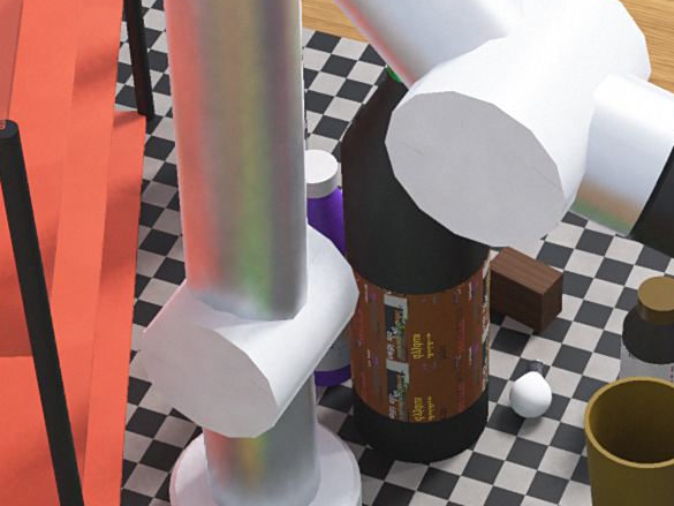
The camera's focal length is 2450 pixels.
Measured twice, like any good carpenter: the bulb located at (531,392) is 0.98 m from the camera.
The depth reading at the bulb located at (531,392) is 0.98 m.
